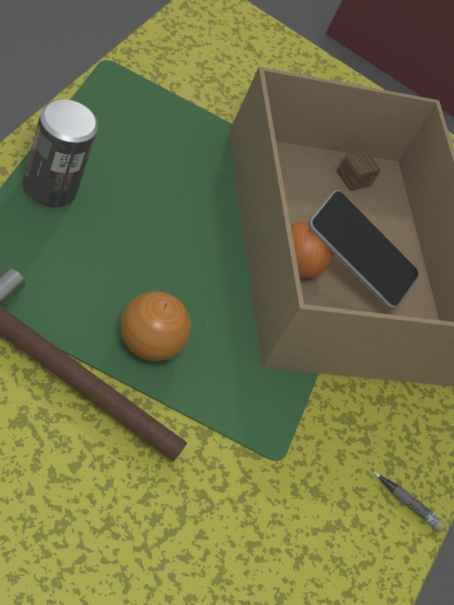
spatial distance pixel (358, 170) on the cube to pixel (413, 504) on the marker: 475 millimetres.
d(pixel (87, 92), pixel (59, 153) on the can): 241 millimetres.
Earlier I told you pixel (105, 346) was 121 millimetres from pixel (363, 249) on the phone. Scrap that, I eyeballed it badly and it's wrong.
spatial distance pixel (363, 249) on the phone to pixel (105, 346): 343 millimetres.
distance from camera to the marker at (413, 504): 1221 millimetres.
